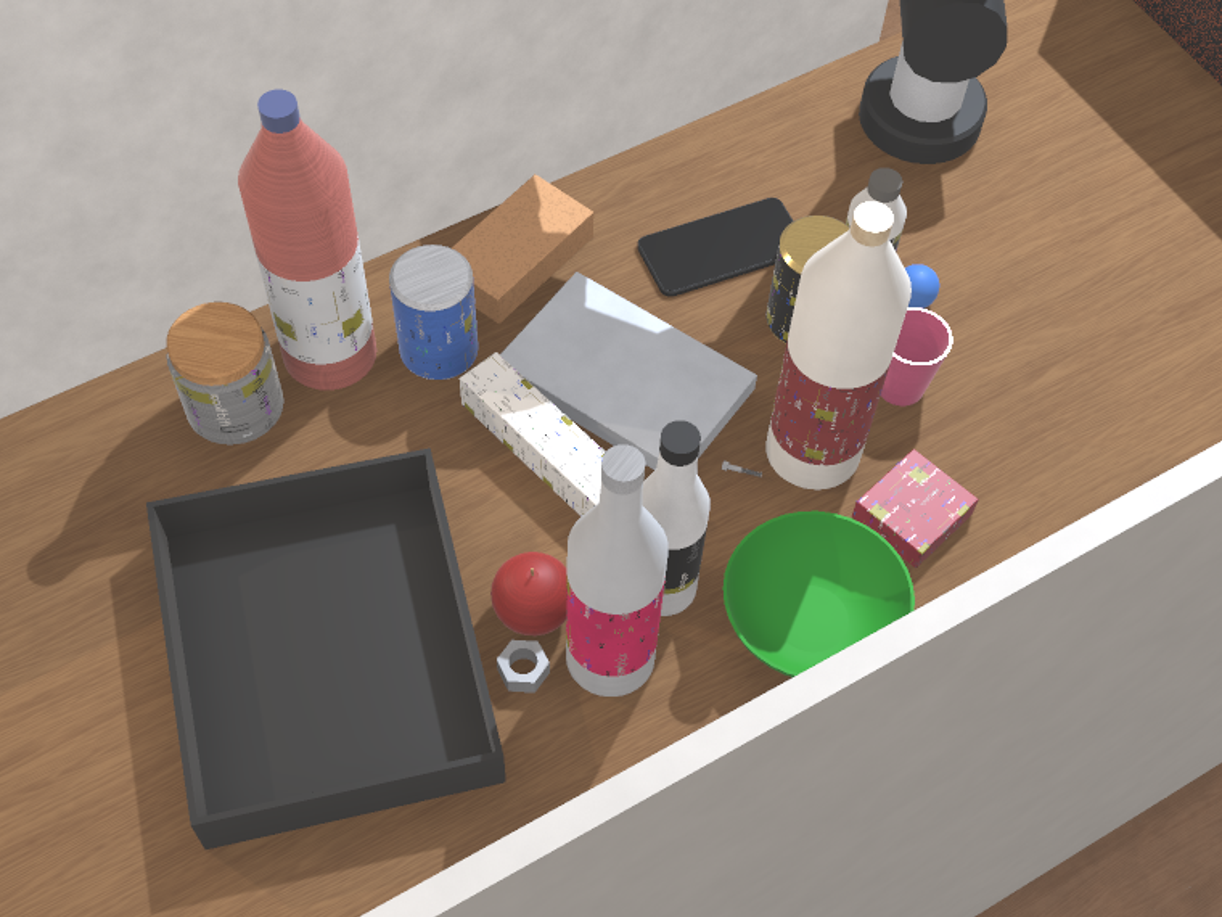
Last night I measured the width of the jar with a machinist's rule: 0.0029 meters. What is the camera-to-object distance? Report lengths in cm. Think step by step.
0.0029 meters can't be right, so I'll go by the picture.
Actual size ~ 8.5 cm
Edges: (177, 388), (272, 357)
Apparent size = sqrt((272 - 177)**2 + (388 - 357)**2) = 100 px
Focal length ~ 1560 px
Distance = focal length * actual size / apparent size = 1560 * 8.5 / 100 = 132.6 cm
